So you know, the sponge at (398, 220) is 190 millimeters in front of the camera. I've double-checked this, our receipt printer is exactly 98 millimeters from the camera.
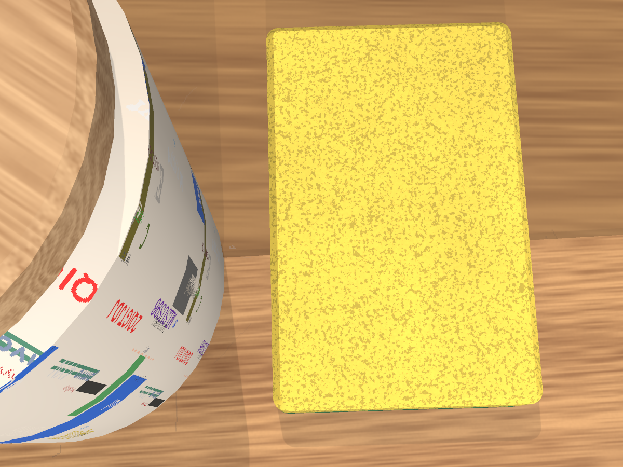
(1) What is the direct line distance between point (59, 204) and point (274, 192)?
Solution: The straight-line distance between point (59, 204) and point (274, 192) is 105 millimeters.
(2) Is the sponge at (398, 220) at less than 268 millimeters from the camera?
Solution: Yes.
